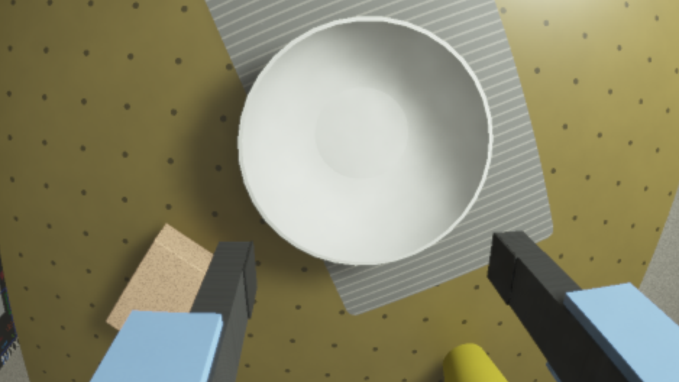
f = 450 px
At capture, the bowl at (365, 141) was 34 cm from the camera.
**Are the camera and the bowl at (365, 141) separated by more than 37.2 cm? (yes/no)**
No

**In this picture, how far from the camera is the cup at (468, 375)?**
Roughly 37.4 cm

